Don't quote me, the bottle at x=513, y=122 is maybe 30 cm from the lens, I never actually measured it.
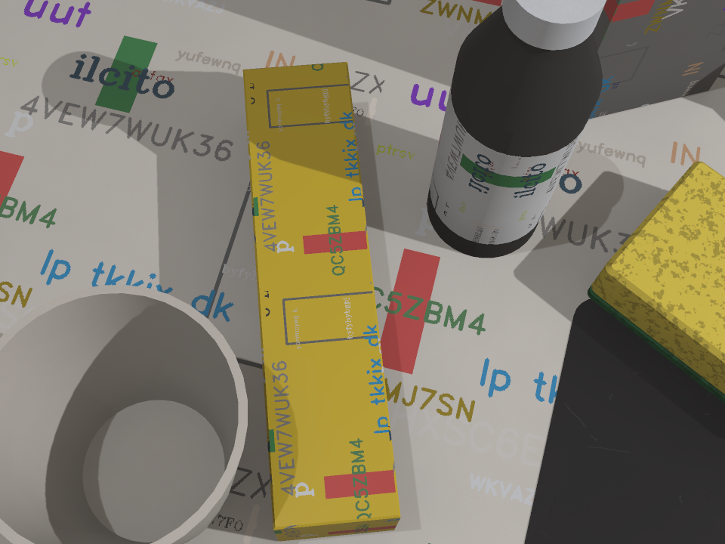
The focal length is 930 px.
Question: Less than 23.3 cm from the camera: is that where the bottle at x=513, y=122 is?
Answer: nope

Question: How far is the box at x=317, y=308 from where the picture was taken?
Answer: 36 cm

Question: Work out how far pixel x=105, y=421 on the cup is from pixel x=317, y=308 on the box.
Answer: 10 cm

